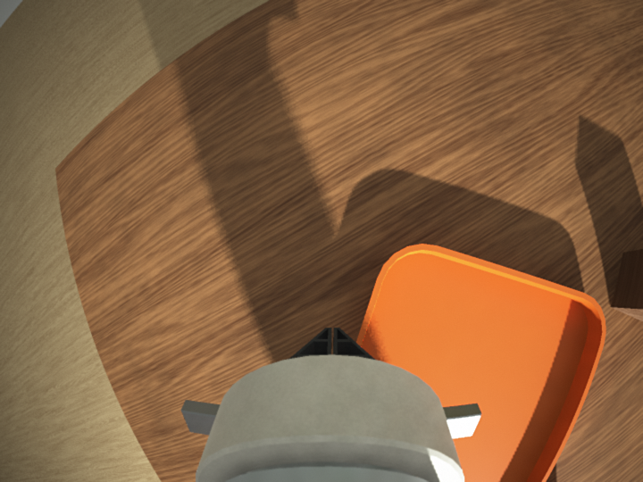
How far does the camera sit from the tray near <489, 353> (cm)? 18.4 centimetres
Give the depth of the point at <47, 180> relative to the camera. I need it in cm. 117 centimetres
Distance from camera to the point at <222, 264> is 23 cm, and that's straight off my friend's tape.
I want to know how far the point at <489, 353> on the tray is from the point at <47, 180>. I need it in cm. 175 centimetres
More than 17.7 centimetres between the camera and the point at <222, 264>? yes
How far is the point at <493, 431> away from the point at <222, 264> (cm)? 22.3 centimetres
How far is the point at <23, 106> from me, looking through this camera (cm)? 136.4 centimetres
